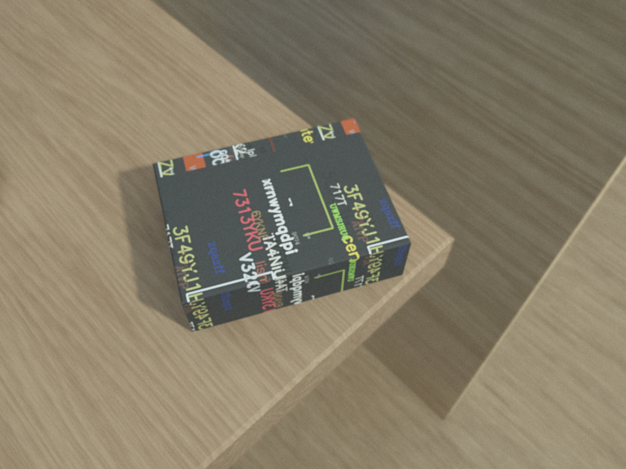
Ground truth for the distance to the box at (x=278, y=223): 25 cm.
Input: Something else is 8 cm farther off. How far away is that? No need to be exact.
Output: 33 cm
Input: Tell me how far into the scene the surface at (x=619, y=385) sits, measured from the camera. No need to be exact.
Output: ~120 cm
